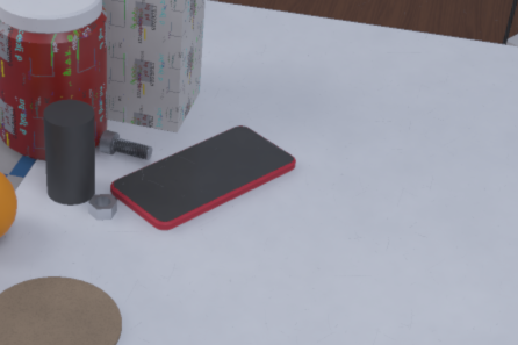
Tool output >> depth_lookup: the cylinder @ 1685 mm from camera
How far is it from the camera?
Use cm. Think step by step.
Distance ≈ 168.5 cm (from the question)
No estimate is needed, so the answer is 168.5 cm.
